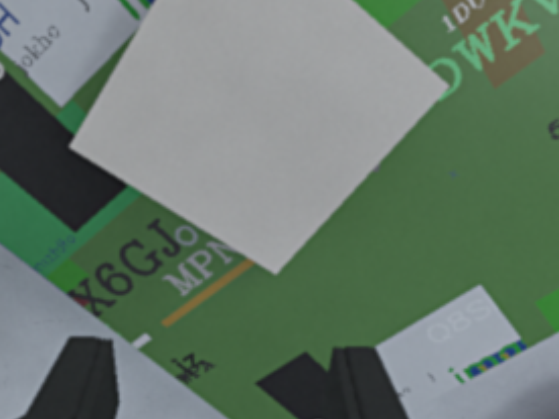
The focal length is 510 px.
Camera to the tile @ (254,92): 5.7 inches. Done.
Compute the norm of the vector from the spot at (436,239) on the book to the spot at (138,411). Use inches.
6.2 inches
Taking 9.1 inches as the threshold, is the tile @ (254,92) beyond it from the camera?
no
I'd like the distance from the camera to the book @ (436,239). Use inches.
7.3 inches
